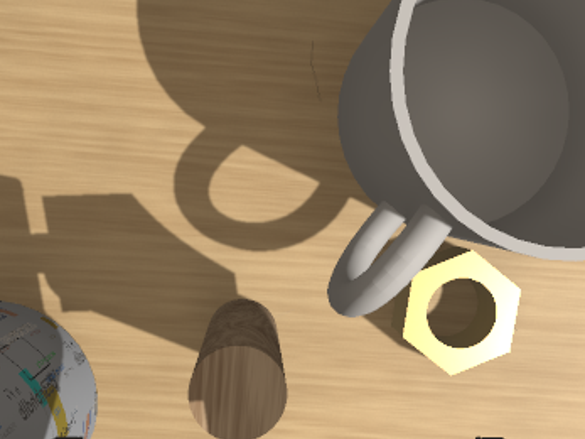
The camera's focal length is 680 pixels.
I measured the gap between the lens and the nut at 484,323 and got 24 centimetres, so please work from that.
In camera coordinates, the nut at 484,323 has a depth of 24 centimetres.
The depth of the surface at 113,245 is 24.3 centimetres.
